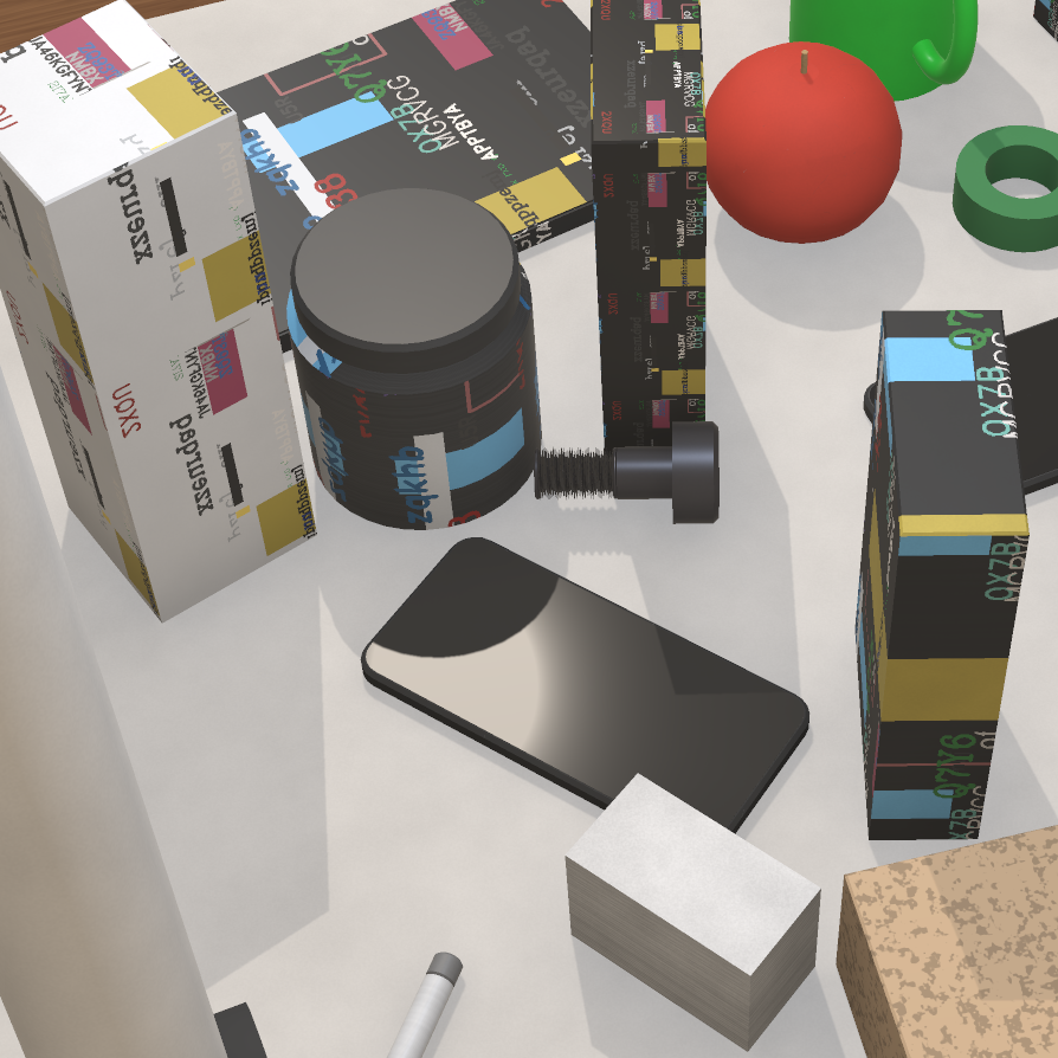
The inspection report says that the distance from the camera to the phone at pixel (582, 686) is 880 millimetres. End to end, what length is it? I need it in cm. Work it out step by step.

Distance from the camera ~ 88.0 cm (from the question)
Edge pixels: (404, 602), (767, 786)
Size in the image = sqrt((767 - 404)**2 + (786 - 602)**2) = 407 px
Focal length ~ 2490 px
True size = distance from the camera * size in the image / focal length = 88.0 * 407 / 2490 = 14.4 cm
